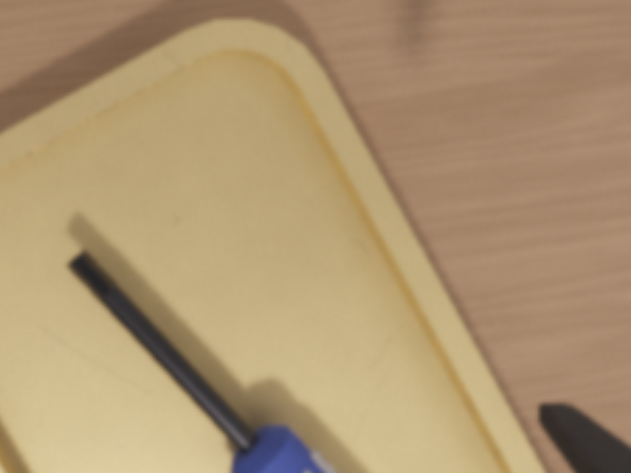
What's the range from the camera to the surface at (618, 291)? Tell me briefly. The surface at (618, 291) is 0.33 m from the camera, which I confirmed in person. 0.33 m.
